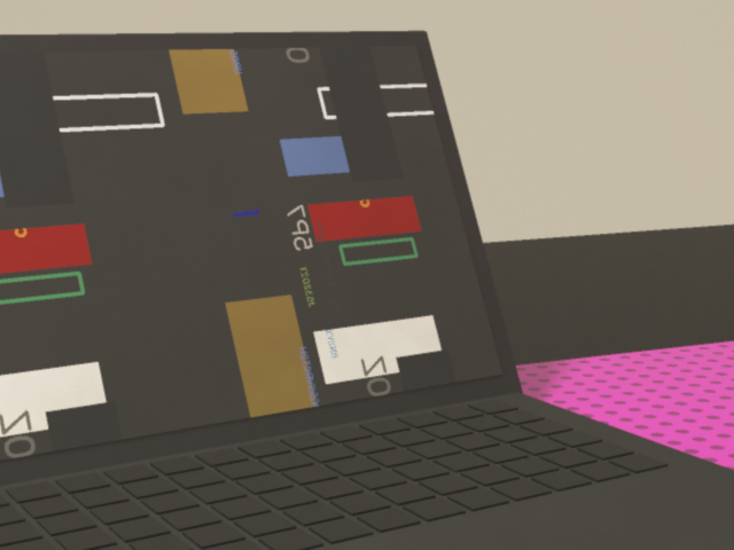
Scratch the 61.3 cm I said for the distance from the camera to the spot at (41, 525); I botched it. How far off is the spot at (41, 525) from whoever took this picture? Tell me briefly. It's 46.5 cm away.
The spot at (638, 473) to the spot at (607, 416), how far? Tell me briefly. Somewhere around 11.9 cm.
